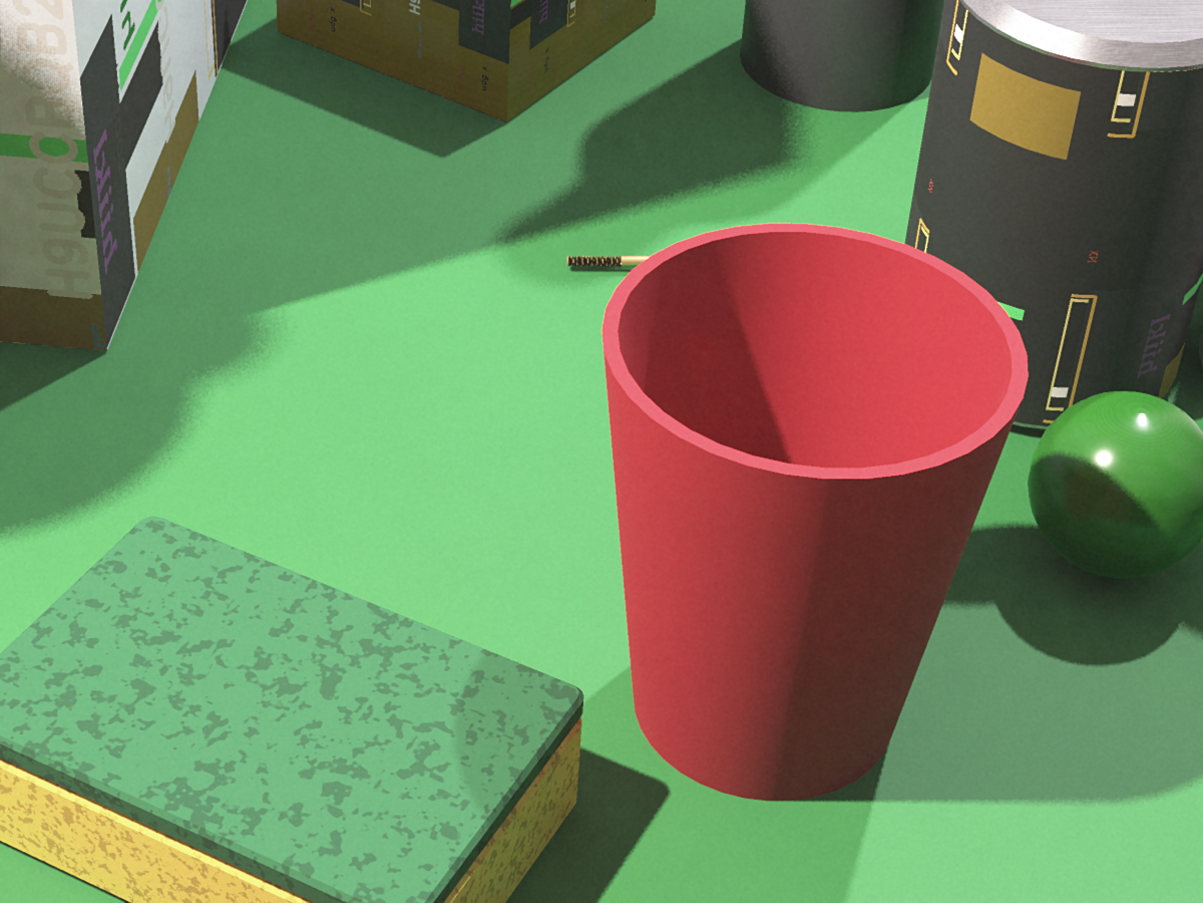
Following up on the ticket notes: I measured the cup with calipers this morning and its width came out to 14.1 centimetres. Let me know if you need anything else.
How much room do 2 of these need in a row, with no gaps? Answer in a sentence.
Going by the figure you gave, it's 28.2 centimetres.
